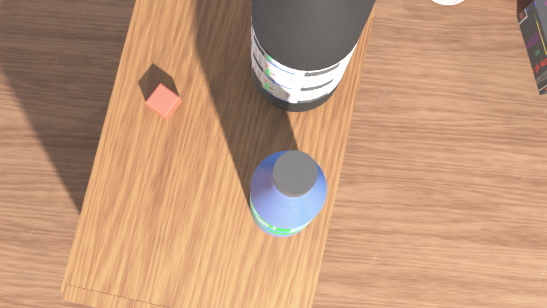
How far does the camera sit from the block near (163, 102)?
0.775 m
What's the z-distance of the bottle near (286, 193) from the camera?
0.558 m
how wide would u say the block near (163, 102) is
0.026 m
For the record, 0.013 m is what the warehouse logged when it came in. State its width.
0.013 m
